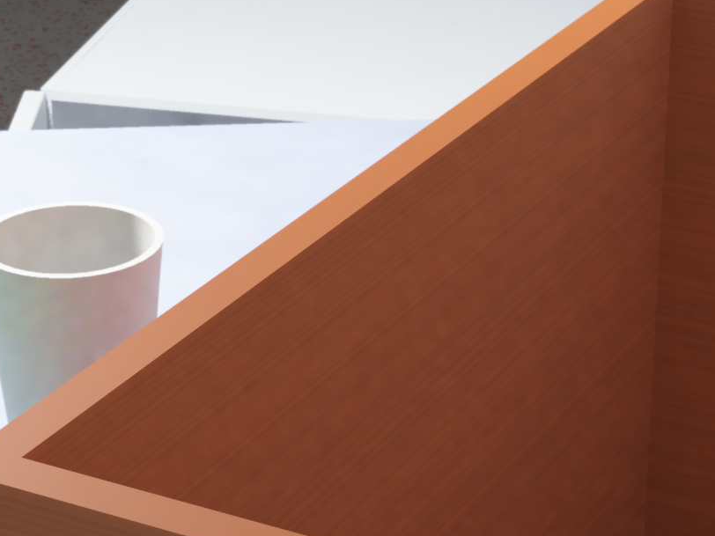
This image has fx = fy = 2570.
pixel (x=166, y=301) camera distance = 114.2 centimeters
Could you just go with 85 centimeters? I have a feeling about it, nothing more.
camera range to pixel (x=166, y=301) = 114.2 centimeters
